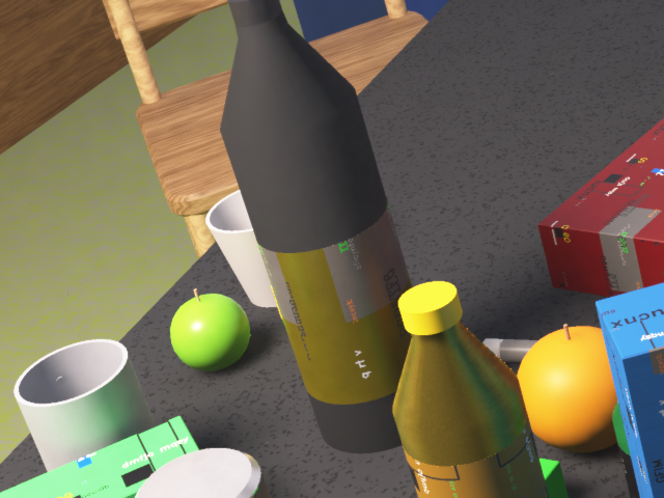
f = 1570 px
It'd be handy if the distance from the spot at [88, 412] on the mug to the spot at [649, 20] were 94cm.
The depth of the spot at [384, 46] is 219cm.
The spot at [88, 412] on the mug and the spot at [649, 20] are 84cm apart.
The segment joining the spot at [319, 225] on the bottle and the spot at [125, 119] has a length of 272cm.
